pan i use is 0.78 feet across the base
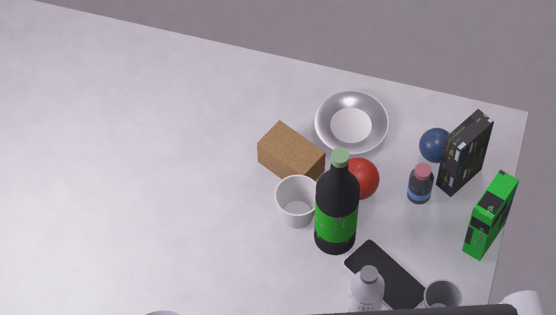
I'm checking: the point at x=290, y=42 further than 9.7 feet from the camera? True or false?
True.

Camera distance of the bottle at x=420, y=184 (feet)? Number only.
7.7

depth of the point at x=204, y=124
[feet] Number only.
8.2

